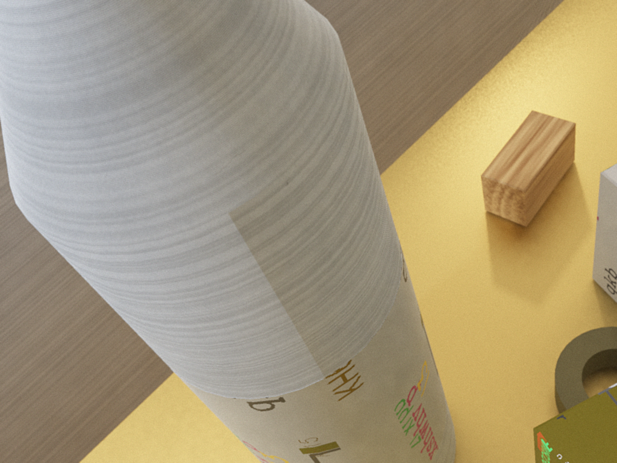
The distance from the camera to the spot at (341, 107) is 15.2 centimetres.
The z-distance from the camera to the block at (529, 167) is 37.7 centimetres.
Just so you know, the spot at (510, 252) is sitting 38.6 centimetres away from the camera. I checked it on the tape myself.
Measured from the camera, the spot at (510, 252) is 38.6 centimetres away.
